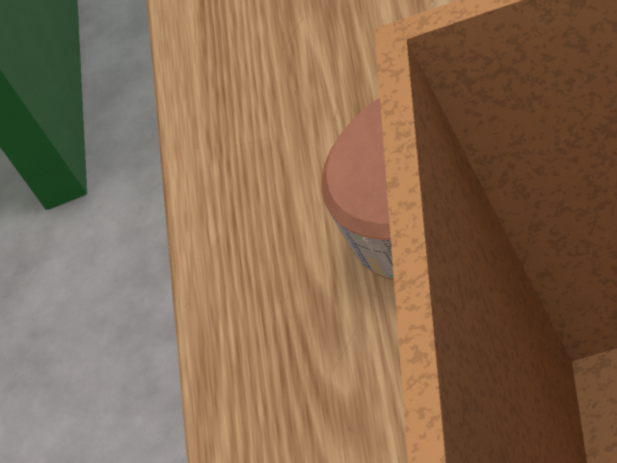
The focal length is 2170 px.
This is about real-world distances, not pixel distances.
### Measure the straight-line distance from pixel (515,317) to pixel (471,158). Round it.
2 in

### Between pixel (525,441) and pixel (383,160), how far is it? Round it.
8 in

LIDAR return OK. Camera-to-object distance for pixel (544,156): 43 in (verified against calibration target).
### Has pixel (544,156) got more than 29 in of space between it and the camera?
yes

